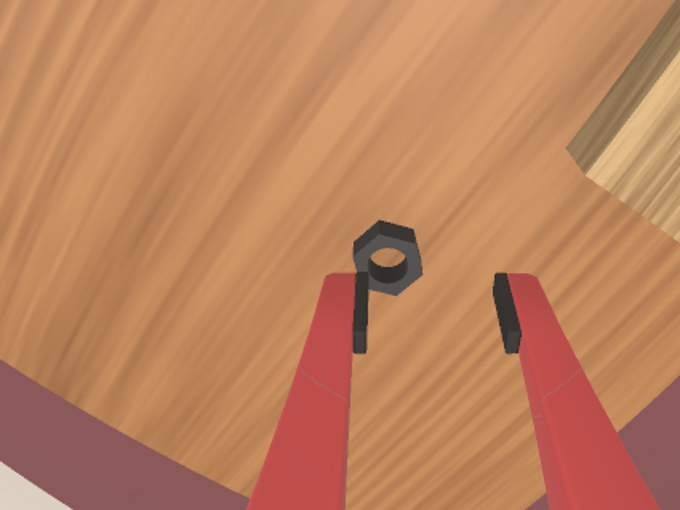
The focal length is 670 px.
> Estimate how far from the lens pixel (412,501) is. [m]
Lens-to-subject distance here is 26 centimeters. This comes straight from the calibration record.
0.26 metres
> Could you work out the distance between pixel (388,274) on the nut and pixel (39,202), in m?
about 0.115 metres
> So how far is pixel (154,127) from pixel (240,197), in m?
about 0.033 metres
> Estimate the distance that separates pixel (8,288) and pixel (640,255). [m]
about 0.217 metres
